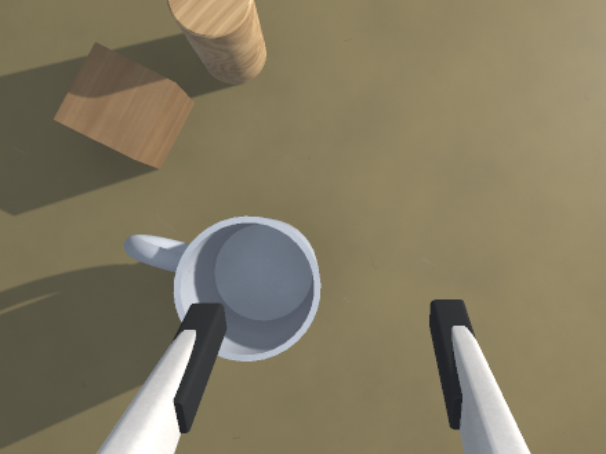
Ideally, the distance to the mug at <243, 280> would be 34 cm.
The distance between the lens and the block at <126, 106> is 29.4 cm.
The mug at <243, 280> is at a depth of 33.7 cm.
